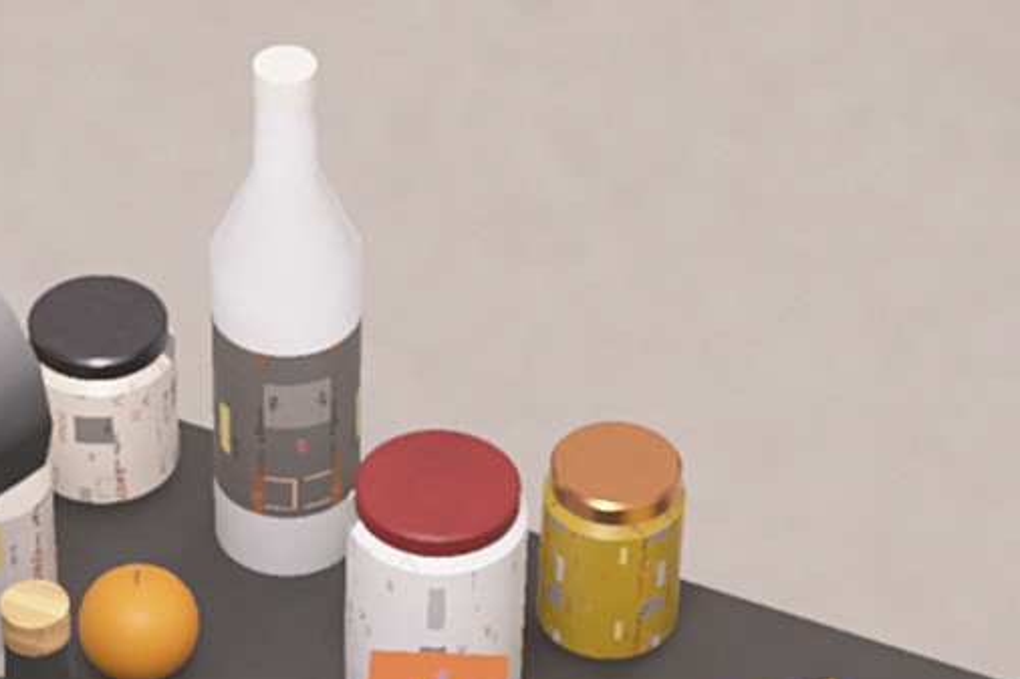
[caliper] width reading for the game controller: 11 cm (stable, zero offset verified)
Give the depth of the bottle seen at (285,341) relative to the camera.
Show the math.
Real size ≈ 7.4 cm
Edge pixels: (212, 310), (361, 310)
Size in the image = 361 - 212 = 149 px
Focal length ≈ 4200 px
Depth = focal length · real size / size in the image = 4200 · 7.4 / 149 = 208.6 cm
